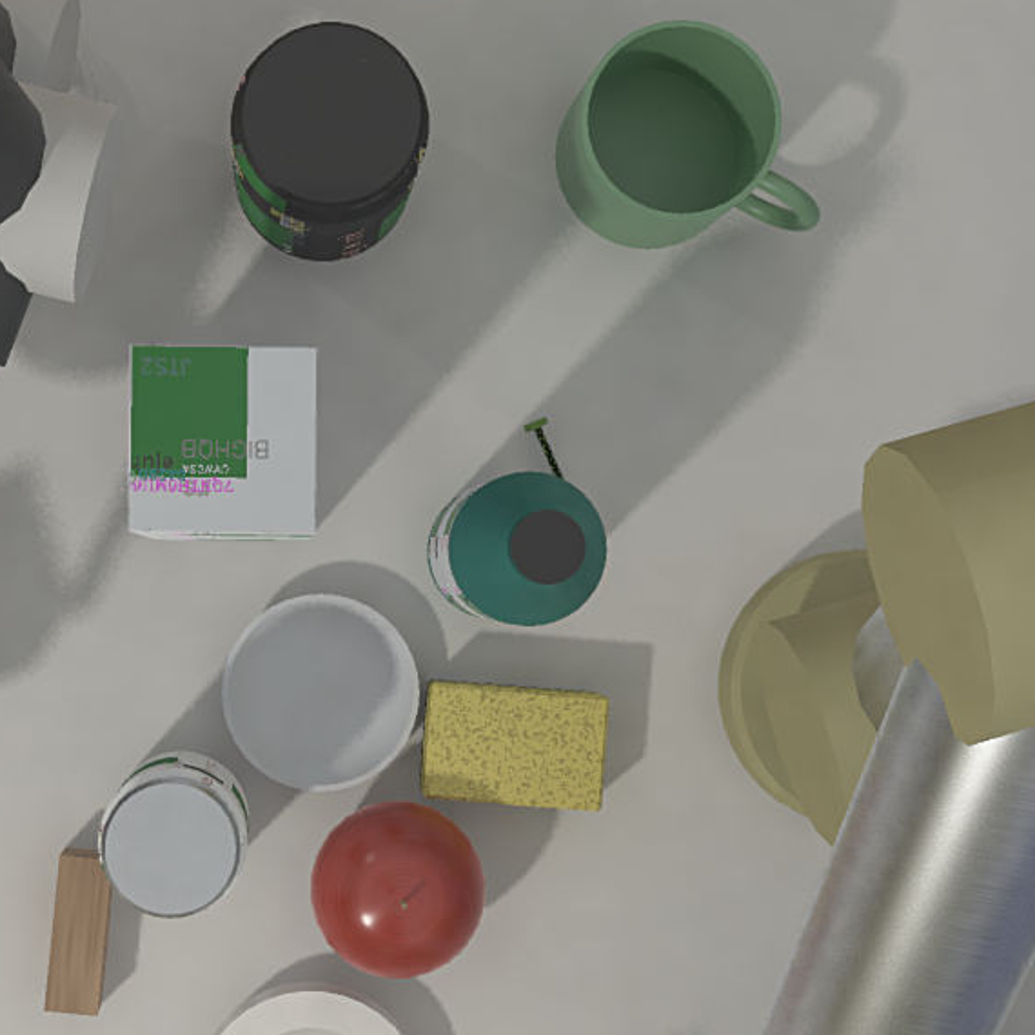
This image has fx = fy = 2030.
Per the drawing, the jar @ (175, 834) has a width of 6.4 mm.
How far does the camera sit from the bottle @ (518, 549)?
81 cm.
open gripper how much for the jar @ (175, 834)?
That 6.4 mm doesn't fit this picture. I'd estimate 6.4 cm.
